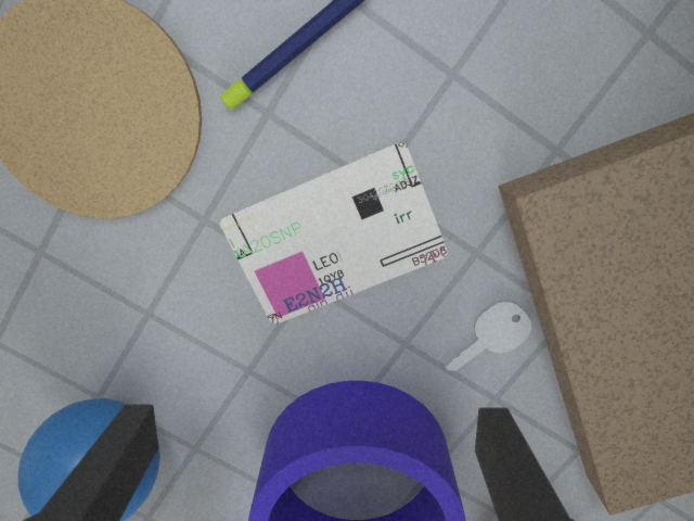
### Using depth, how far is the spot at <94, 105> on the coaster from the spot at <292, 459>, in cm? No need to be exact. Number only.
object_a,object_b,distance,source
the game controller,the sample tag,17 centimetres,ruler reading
16

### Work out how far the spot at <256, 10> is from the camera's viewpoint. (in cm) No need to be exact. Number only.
20

